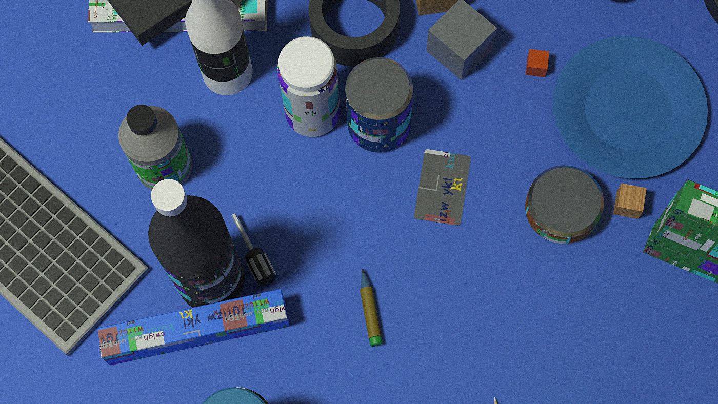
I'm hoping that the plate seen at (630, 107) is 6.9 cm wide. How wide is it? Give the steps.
Depth ≈ 142.5 cm
Edge pixels: (553, 107), (706, 107)
Size in pixels = 706 - 553 = 153 px
Focal length ≈ 1230 px
Real size = depth × size in pixels / focal length = 142.5 × 153 / 1230 = 17.7 cm
